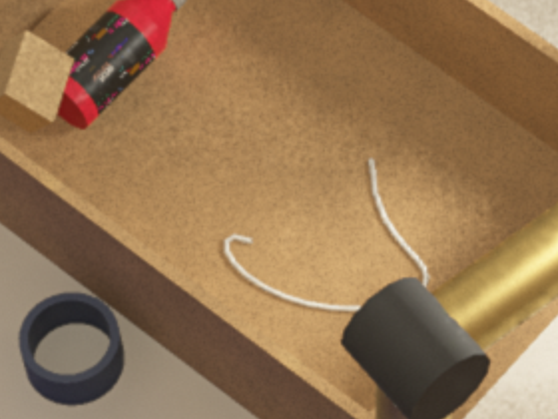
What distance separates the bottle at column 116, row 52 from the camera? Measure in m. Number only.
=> 3.84
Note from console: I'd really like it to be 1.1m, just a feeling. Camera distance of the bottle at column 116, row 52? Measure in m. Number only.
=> 3.84
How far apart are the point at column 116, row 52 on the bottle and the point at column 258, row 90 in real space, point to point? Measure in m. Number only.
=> 0.14
